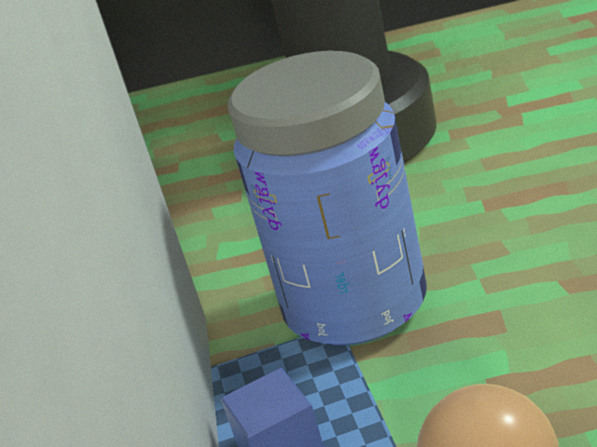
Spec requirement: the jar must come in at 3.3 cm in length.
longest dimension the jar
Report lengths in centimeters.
about 11.3 cm
